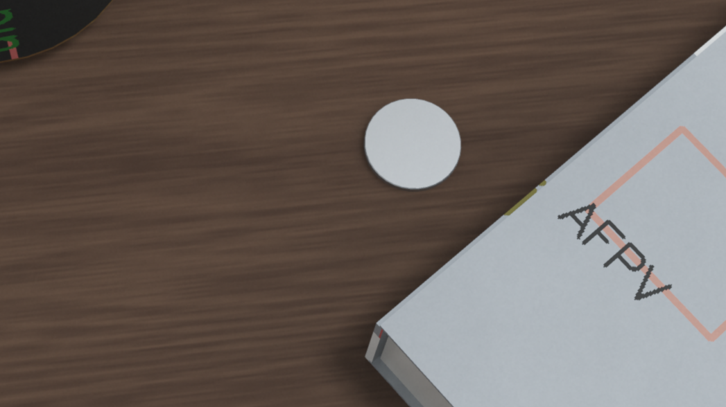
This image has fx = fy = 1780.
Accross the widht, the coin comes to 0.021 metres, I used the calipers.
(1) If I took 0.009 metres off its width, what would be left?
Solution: 0.012 metres
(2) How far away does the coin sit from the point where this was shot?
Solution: about 0.385 metres
